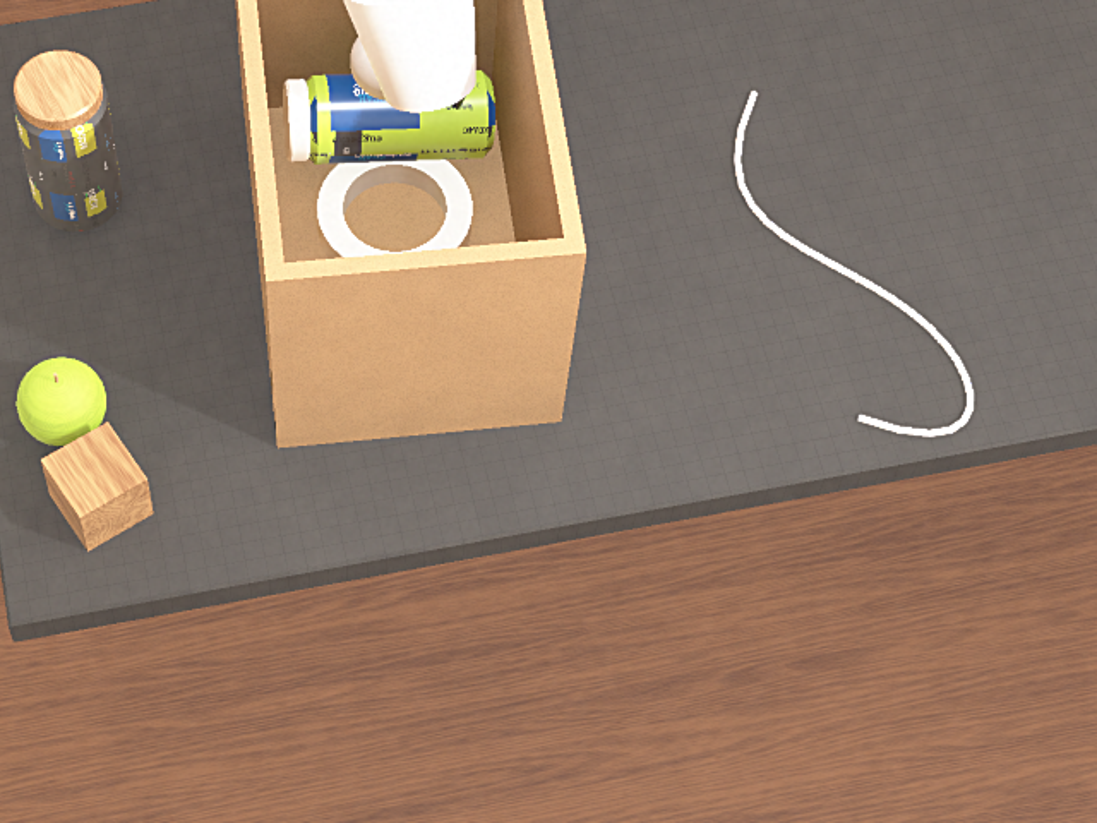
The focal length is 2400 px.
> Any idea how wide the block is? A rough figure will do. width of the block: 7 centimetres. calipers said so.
7 centimetres
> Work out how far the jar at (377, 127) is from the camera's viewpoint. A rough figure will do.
About 195 centimetres
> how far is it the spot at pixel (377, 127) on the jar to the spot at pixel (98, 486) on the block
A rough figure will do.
About 38 centimetres
